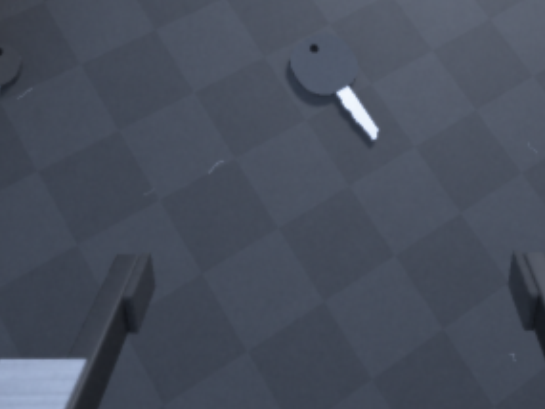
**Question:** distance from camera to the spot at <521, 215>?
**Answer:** Close to 26.8 cm.

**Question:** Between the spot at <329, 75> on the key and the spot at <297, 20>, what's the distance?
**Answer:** Close to 3.1 cm.

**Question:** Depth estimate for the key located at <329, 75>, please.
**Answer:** Its depth is about 27.8 cm.

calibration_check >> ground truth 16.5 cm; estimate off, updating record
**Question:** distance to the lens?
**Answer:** The camera is 16.5 cm from the key located at <329, 75>.

